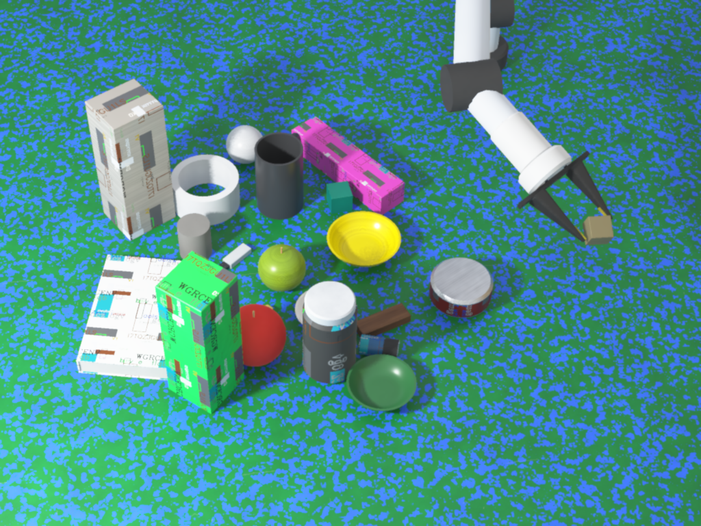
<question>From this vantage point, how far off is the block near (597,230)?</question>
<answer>1.65 m</answer>
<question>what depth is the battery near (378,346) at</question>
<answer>1.65 m</answer>
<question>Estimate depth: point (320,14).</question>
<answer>2.16 m</answer>
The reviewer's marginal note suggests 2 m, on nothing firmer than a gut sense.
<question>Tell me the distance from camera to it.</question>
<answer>2.16 m</answer>
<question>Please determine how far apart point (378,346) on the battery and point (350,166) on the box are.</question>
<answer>0.32 m</answer>
